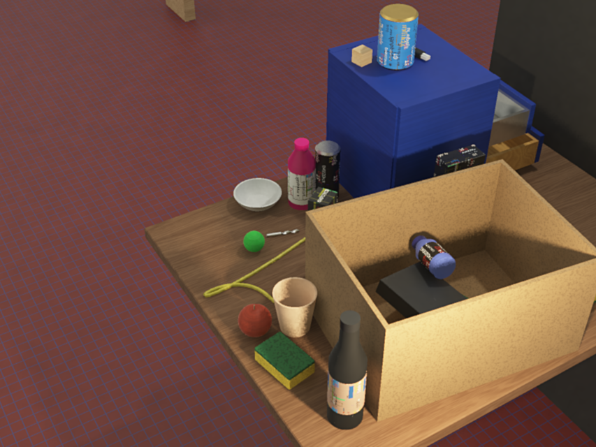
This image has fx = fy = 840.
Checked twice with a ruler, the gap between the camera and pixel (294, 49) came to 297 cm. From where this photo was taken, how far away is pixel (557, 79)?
The depth is 144 cm.
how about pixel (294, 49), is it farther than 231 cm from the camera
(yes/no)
yes
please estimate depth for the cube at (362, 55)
The camera is 127 cm from the cube at (362, 55).
